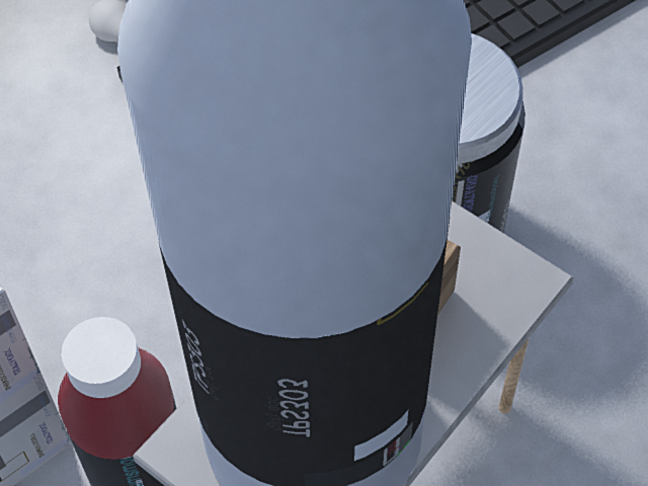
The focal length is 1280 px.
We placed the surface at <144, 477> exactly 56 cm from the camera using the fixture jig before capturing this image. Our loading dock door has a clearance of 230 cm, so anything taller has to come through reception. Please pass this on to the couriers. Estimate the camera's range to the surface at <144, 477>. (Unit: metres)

0.56

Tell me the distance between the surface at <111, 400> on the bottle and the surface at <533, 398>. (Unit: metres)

0.226

